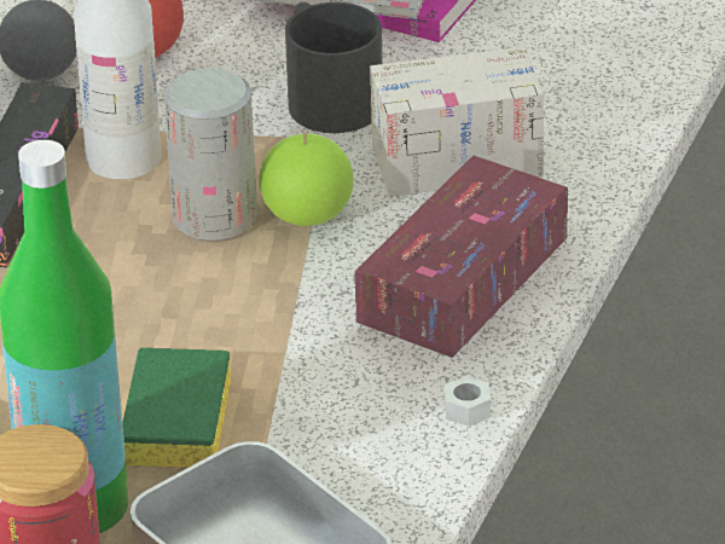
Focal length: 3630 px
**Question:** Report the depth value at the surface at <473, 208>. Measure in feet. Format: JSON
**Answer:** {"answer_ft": 9}

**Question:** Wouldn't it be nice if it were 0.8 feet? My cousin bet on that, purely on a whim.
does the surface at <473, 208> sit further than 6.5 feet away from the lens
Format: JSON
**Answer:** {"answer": true}

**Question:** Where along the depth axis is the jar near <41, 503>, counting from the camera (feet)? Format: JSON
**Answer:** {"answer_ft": 7.9}

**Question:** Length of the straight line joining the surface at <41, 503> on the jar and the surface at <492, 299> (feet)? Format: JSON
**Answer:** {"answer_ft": 1.5}

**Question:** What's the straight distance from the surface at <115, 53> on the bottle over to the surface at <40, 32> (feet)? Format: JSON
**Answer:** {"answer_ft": 0.5}

